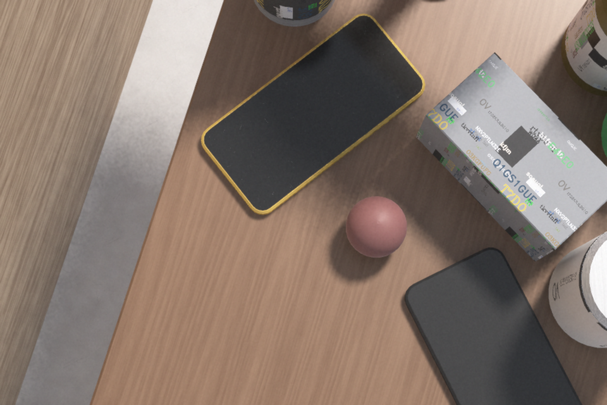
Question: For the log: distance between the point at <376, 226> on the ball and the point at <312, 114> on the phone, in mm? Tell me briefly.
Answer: 103 millimeters

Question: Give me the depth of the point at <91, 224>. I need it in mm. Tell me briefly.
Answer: Around 1778 millimeters.

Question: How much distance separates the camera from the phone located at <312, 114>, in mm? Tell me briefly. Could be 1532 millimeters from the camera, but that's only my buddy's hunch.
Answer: Roughly 887 millimeters from the viewpoint.

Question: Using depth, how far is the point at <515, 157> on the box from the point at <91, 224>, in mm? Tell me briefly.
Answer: Roughly 1058 millimeters in a straight line.

